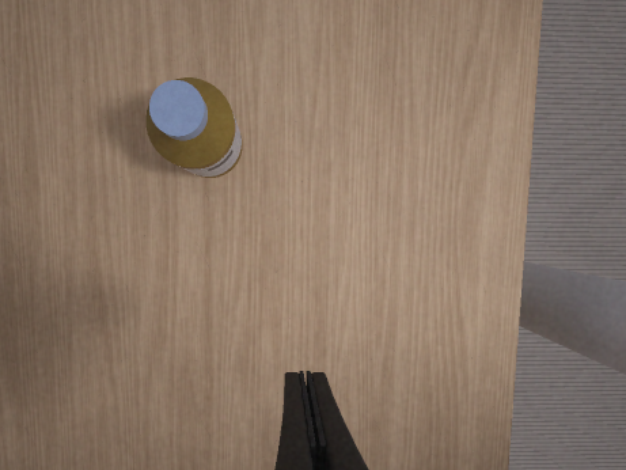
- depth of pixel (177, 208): 32.8 centimeters
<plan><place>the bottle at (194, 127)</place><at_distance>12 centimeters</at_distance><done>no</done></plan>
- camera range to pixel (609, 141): 132.5 centimeters
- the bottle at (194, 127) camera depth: 21.4 centimeters
